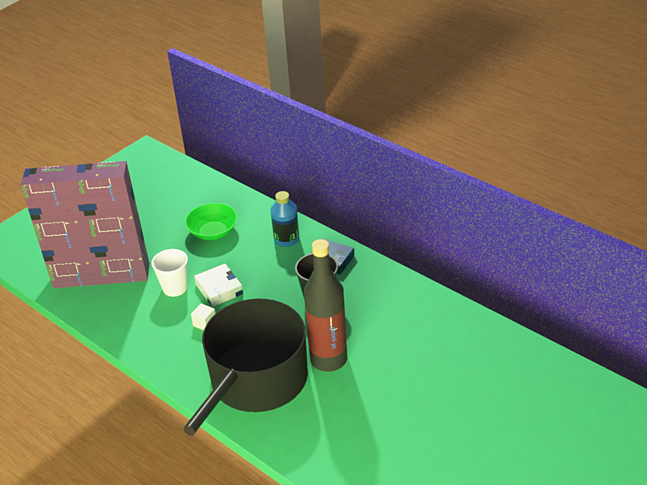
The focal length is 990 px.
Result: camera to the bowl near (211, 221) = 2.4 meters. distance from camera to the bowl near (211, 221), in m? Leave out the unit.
2.4
